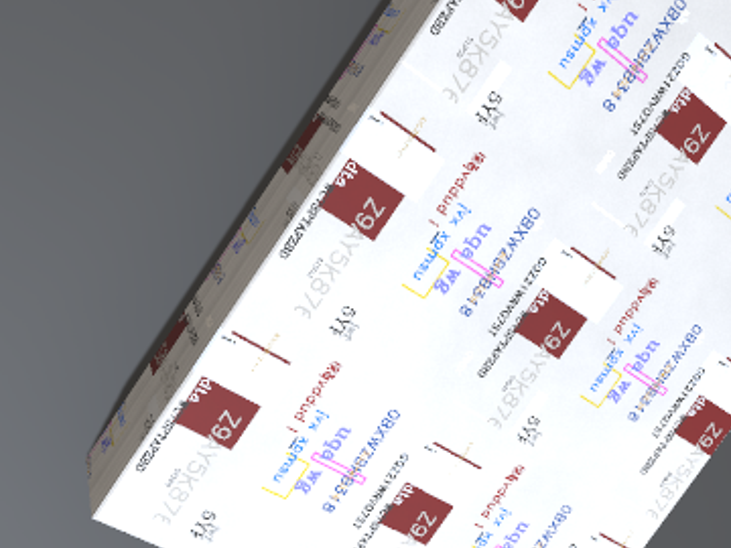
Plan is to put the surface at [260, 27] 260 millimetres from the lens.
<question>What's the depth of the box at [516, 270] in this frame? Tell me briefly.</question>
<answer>Maybe 360 millimetres.</answer>
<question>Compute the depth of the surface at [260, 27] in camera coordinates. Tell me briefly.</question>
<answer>About 360 millimetres.</answer>
